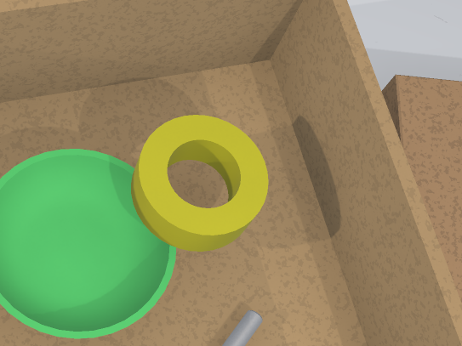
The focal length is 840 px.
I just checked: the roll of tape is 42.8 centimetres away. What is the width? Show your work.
Distance: about 42.8 cm (from the question)
Edges: (146, 141), (248, 223)
Size in pixels = sqrt((248 - 146)^2 + (223 - 141)^2) = 131 px
True size = distance * size in pixels / focal length = 42.8 * 131 / 840 = 6.7 cm
